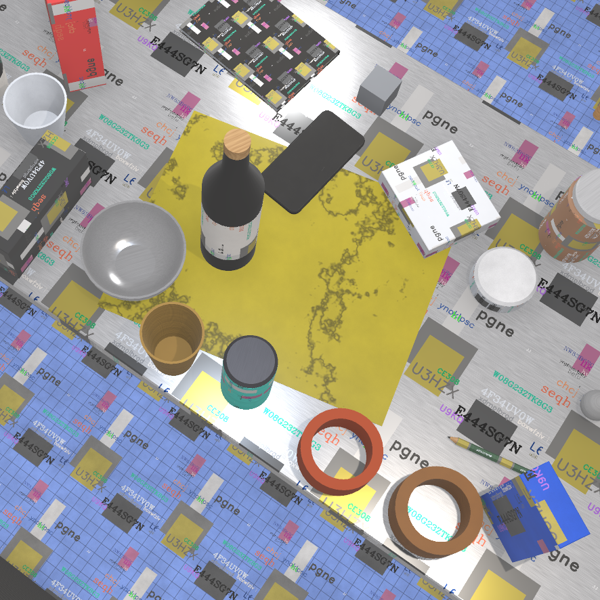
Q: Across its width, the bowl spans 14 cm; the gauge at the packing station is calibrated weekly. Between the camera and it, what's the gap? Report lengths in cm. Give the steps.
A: Physical size: about 14.0 cm (given)
Endpoints: (80, 250), (185, 250)
Apparent size = 185 - 80 = 105 px
Focal length: about 1020 px
Distance from the camera = focal length * physical size / apparent size = 1020 * 14.0 / 105 = 136.0 cm
